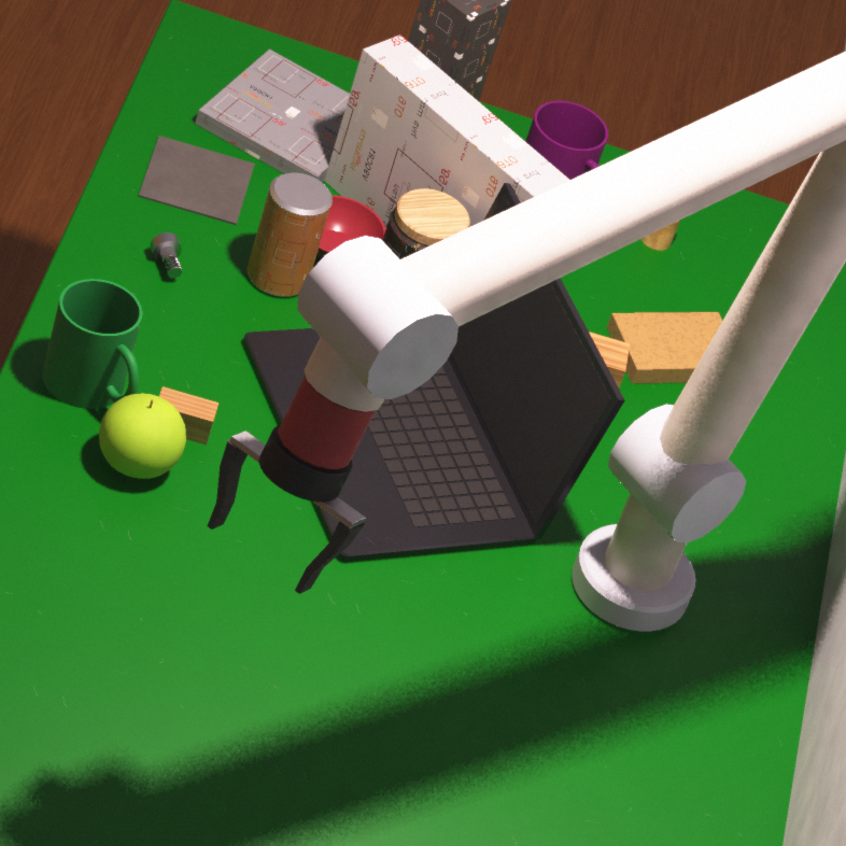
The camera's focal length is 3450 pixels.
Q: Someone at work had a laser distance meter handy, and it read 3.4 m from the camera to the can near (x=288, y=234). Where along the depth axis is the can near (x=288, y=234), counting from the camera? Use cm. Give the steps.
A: Distance ≈ 340.0 cm (from the question)
Answer: 340.0 cm
